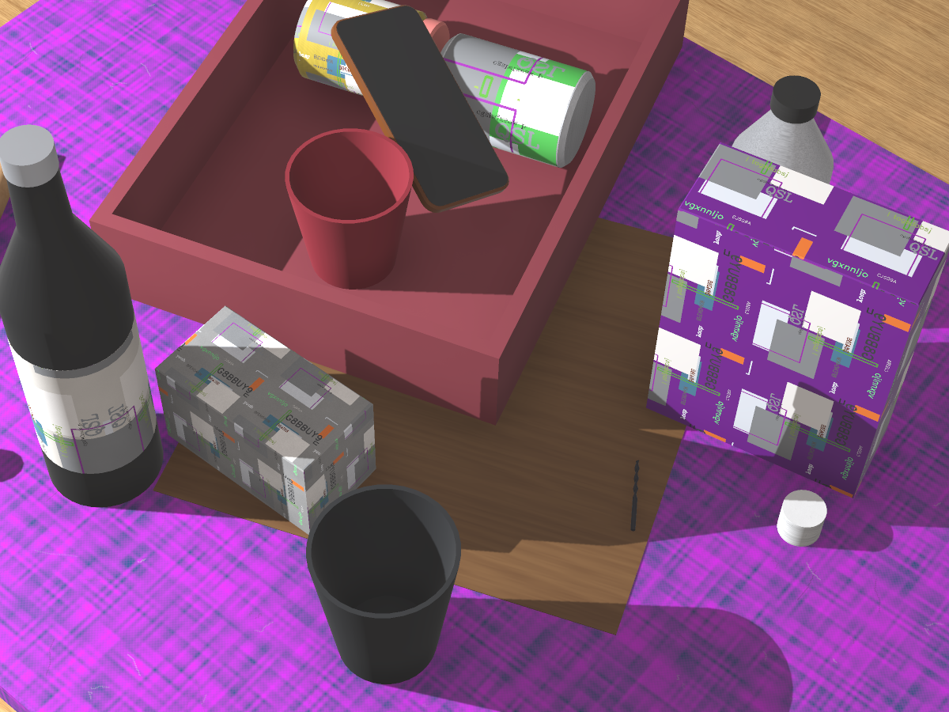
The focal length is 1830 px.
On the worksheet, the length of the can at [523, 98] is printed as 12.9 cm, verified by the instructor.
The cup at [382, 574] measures 10.7 cm across.
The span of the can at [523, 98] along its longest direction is 12.9 cm.
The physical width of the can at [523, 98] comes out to 9.2 cm.
